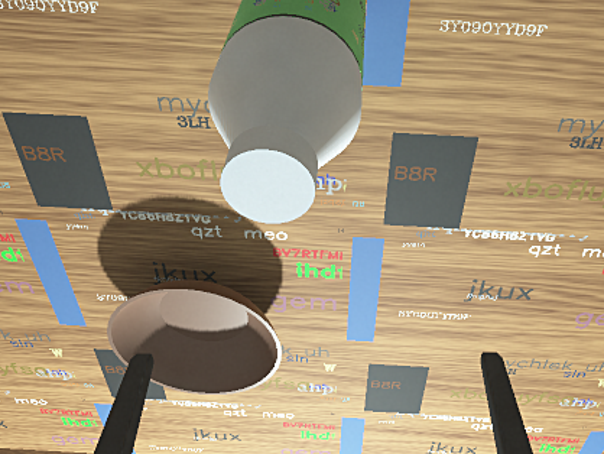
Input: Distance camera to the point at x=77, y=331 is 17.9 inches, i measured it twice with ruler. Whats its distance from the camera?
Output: 17.9 inches
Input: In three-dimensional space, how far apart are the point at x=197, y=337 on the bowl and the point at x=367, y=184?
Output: 7.1 inches
